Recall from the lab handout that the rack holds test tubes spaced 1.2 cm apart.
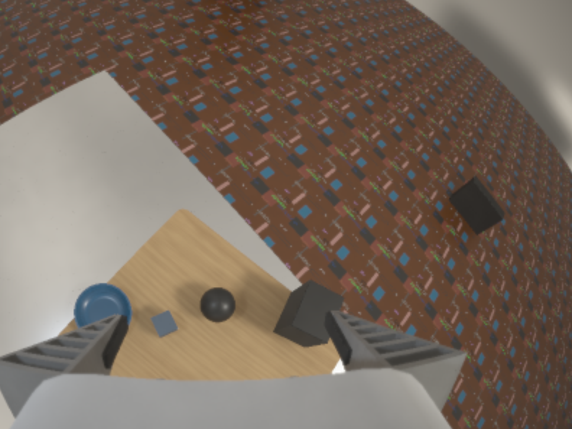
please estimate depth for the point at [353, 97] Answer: 192 cm
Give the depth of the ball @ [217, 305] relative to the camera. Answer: 39.9 cm
